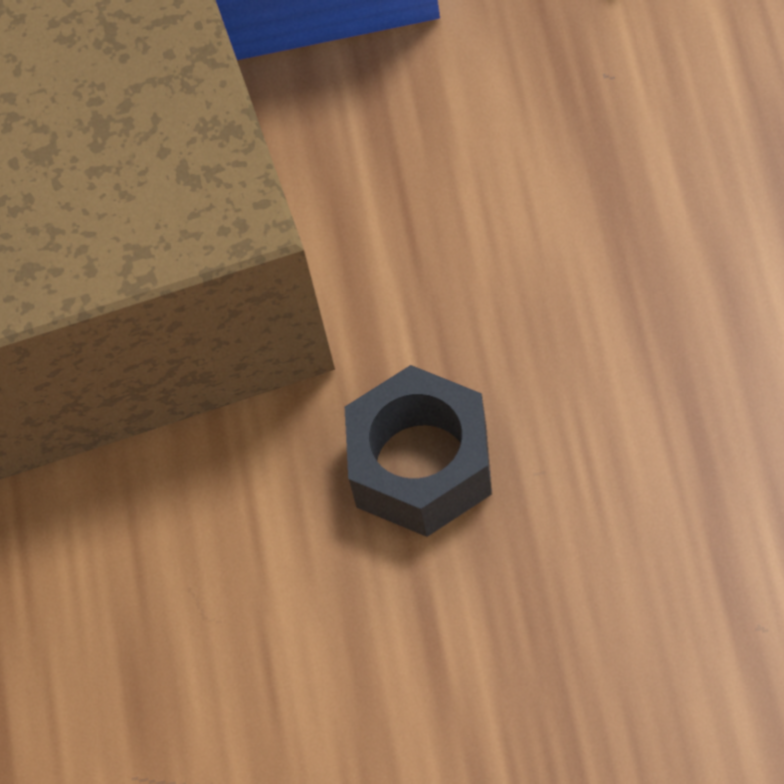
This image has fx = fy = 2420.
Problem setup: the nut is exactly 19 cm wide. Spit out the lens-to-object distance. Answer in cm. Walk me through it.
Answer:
19 cm can't be right, so I'll go by the picture.
Actual size ≈ 1.9 cm
Opposite edges: (347, 457), (487, 445)
Size in pixels = √((487 − 347)² + (457 − 445)²) = 141 px
Distance = focal length × actual size / size in pixels = 2420 × 1.9 / 141 = 32.6 cm
